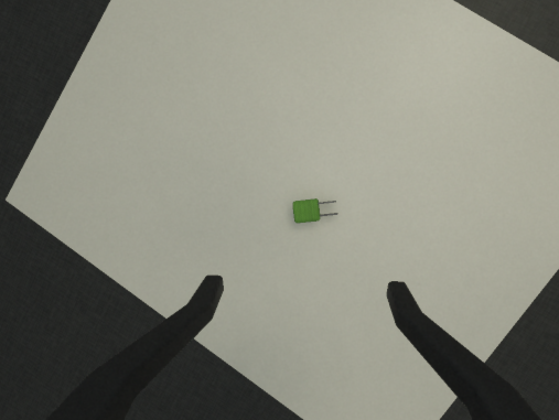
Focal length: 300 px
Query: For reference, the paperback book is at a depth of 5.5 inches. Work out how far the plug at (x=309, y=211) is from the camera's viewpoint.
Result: About 12 inches
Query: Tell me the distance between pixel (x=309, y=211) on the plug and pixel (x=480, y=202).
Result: About 7 inches
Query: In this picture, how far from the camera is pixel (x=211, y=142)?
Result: About 13 inches
